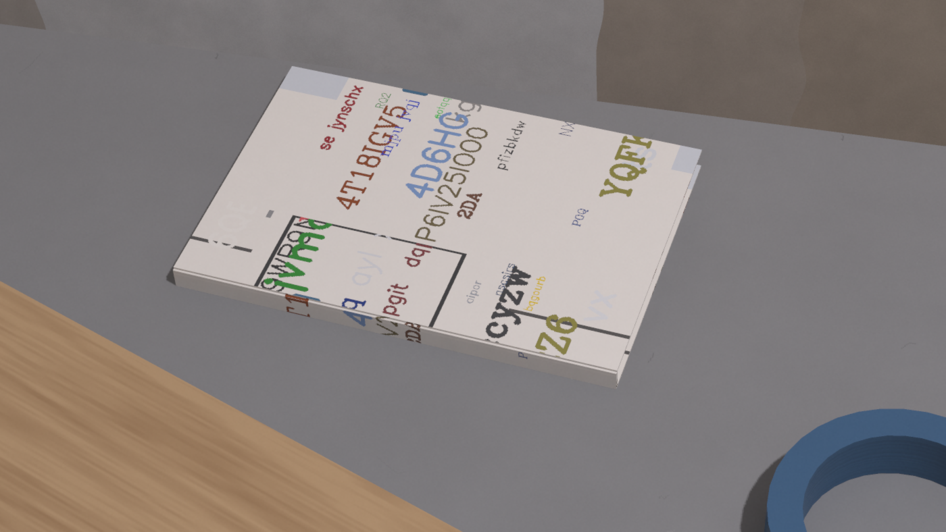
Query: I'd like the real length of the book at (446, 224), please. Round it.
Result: About 8 inches
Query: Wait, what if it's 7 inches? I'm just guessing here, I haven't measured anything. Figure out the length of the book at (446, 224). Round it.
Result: About 8 inches
